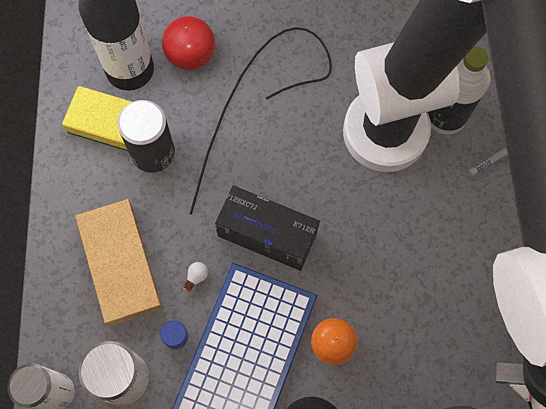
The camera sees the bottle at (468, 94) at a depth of 1.08 meters.
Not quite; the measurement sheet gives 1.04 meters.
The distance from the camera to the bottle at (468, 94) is 1.04 meters.
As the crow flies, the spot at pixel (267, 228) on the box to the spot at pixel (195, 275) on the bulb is 0.12 meters.
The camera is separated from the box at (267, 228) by 1.05 meters.
